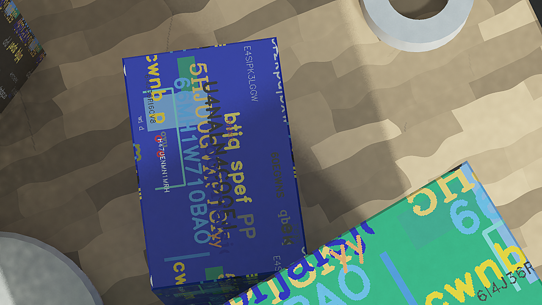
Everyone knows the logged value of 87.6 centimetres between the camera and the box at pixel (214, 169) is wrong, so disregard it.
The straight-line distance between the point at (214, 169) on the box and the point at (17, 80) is 20.5 centimetres.
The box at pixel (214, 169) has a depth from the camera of 63.6 centimetres.
